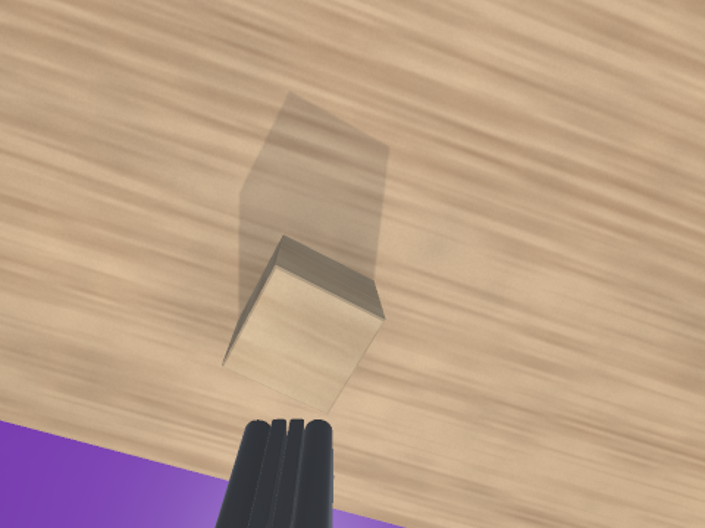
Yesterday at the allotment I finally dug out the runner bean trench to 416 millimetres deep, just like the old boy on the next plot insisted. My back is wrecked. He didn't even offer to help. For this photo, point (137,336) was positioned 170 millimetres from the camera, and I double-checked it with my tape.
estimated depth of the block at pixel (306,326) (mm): 138
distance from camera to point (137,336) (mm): 170
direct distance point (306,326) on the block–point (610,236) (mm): 101
